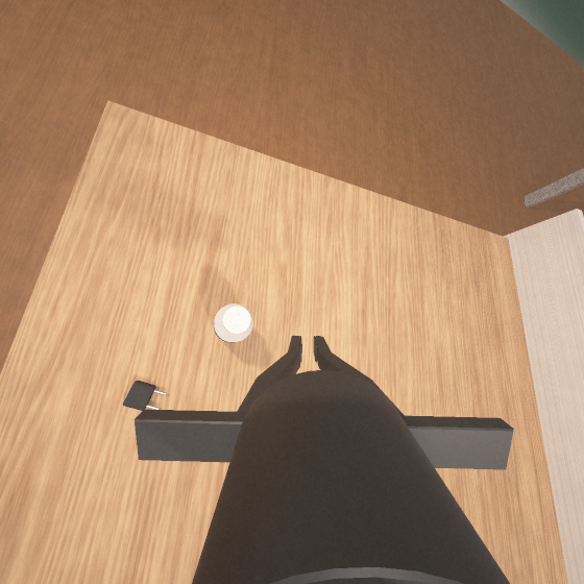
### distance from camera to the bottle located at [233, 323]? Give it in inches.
Roughly 9.7 inches

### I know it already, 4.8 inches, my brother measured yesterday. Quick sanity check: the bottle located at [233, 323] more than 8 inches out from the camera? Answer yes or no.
No

